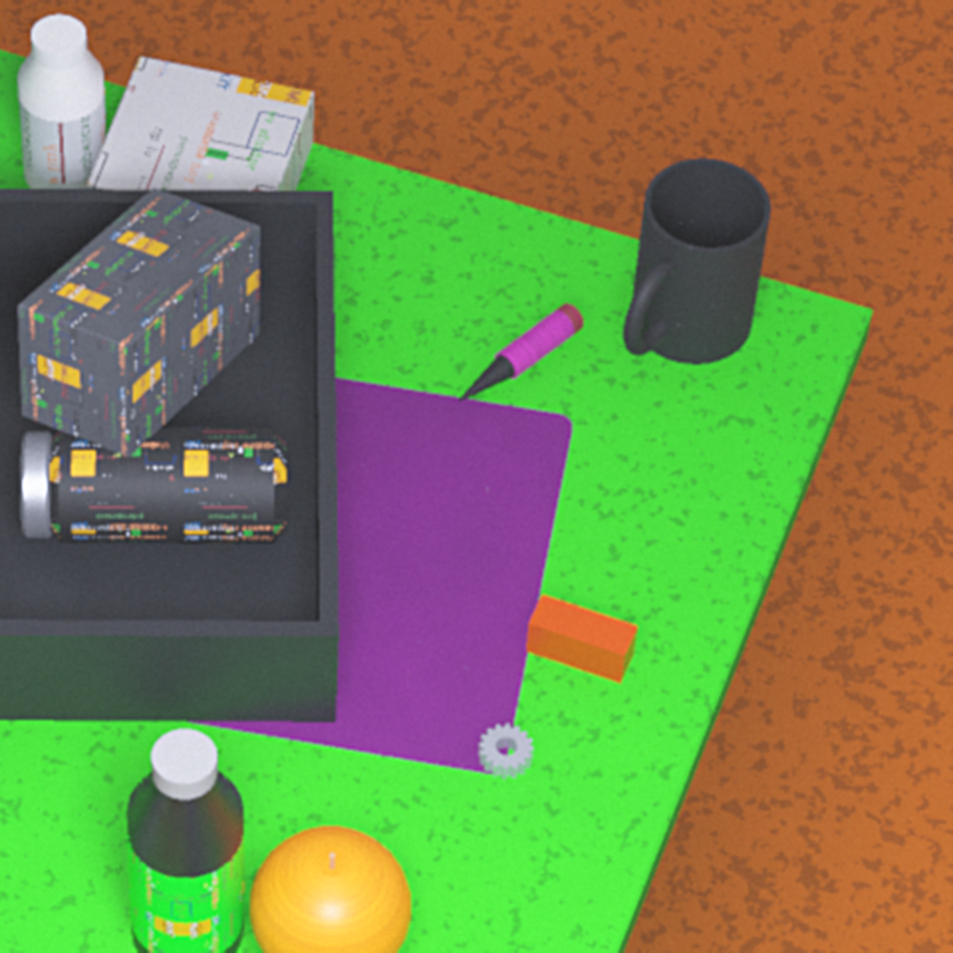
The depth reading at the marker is 2.09 metres.
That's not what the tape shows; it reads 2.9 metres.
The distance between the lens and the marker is 2.9 metres.
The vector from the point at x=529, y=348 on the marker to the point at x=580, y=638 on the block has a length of 0.28 metres.
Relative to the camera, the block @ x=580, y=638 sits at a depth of 2.72 metres.
